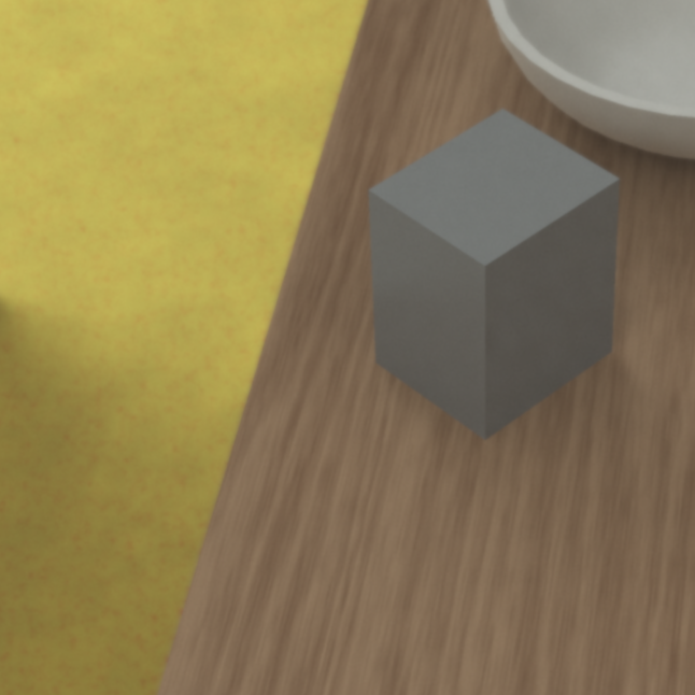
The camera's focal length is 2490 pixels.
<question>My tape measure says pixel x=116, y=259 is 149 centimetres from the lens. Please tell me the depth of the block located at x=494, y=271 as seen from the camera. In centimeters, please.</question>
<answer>44.2</answer>
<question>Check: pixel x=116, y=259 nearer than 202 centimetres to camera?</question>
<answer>Yes.</answer>
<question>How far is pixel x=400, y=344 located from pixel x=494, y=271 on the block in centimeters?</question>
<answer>3.8</answer>
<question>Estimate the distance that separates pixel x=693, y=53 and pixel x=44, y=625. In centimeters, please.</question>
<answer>79.2</answer>
